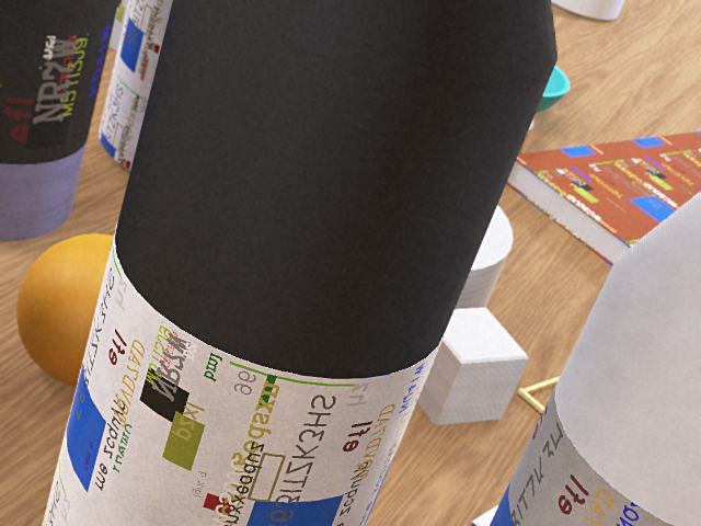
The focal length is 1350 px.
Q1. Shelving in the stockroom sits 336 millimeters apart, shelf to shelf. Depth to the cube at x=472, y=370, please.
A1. 566 millimeters

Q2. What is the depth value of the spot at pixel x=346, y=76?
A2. 272 millimeters

